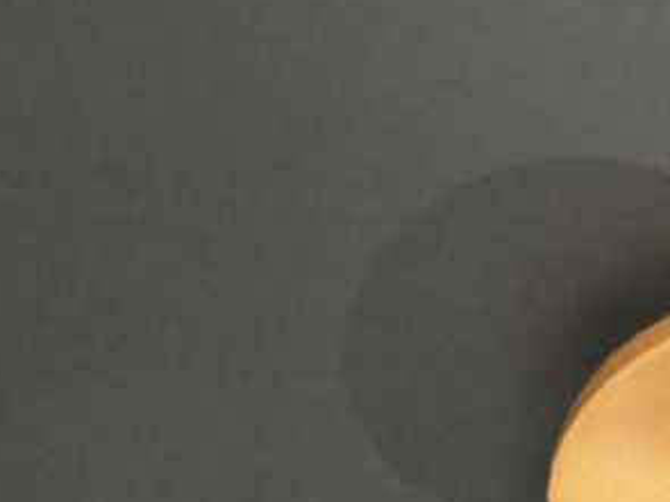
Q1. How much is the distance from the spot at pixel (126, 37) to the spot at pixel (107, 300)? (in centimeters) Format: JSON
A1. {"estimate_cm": 9.6}

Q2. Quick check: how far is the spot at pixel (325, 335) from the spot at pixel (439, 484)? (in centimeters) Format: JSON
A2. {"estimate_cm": 8.4}

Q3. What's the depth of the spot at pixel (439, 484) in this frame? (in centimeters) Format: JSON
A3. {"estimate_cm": 40}

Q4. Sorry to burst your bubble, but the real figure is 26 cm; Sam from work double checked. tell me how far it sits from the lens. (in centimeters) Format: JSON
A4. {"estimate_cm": 26}

